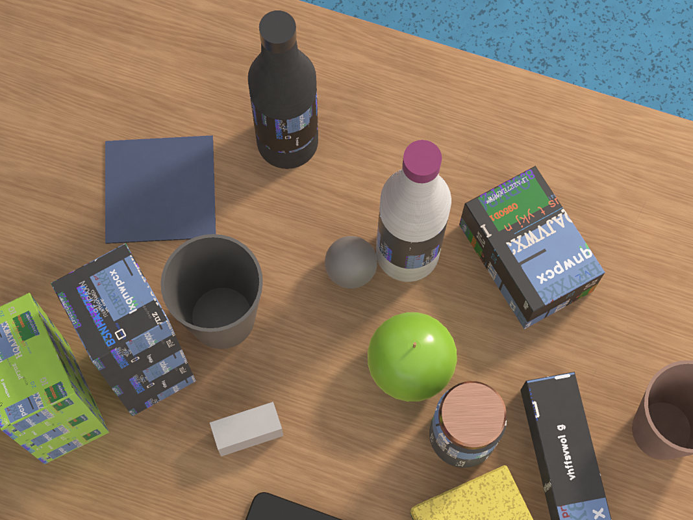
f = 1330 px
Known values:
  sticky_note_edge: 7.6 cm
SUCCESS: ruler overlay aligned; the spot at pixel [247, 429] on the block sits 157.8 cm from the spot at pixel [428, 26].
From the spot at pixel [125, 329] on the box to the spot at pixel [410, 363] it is 31.4 cm.
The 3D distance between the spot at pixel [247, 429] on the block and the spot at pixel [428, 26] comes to 157.8 cm.
